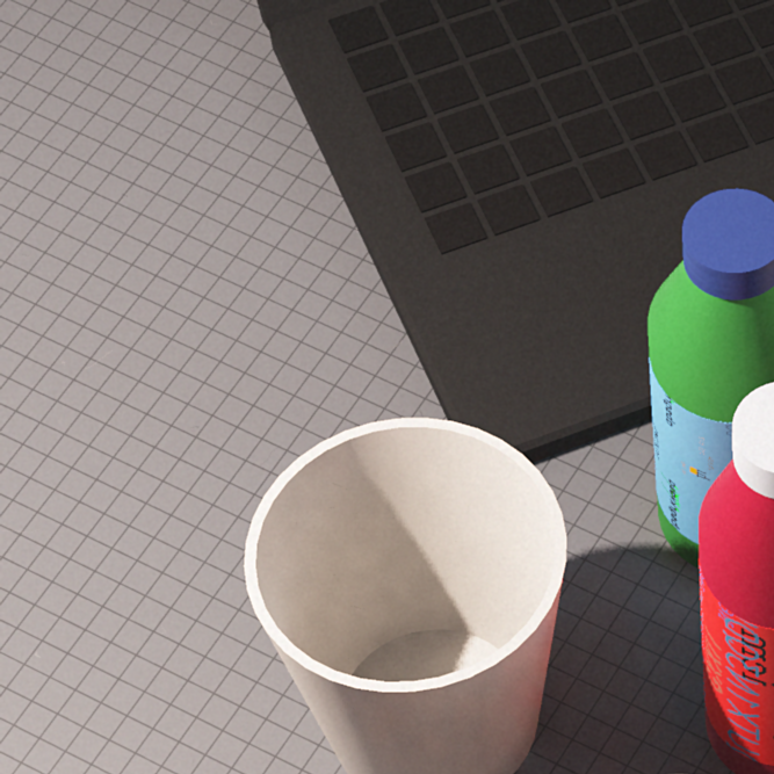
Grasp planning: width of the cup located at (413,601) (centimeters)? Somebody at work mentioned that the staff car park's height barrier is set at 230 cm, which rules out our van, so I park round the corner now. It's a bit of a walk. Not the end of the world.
8.7 cm
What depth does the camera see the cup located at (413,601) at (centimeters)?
105.1 cm
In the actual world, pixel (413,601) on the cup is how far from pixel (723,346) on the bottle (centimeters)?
14 cm
